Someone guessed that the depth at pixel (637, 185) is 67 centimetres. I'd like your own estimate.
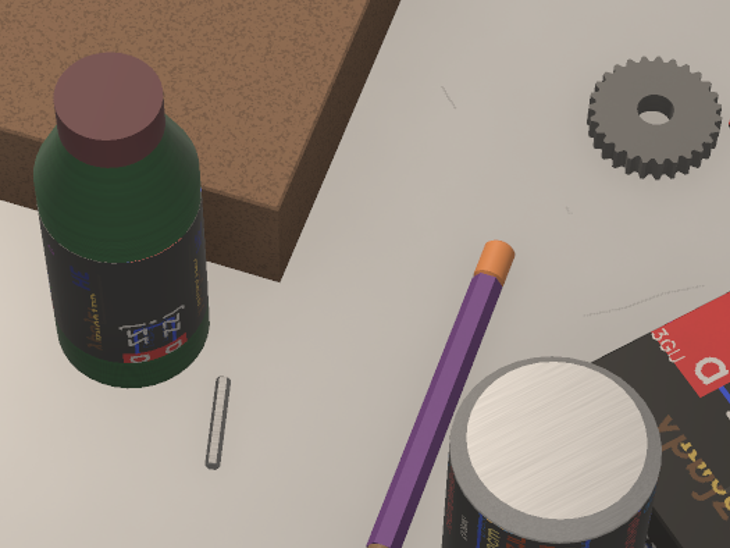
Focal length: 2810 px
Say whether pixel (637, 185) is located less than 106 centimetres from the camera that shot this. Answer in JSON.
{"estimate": true}

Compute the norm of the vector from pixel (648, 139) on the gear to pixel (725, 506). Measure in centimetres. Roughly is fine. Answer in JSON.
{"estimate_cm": 15}

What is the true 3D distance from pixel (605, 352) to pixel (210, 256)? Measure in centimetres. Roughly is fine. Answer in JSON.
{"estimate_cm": 13}

